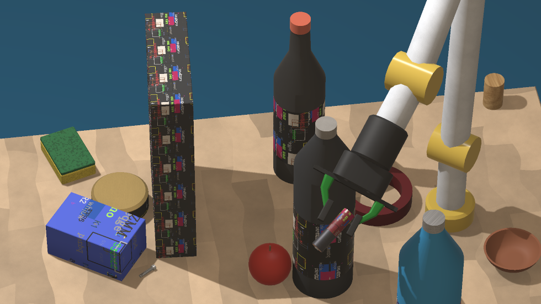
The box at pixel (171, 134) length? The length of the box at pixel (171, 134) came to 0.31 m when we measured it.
0.31 m.

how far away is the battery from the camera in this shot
3.34 m.

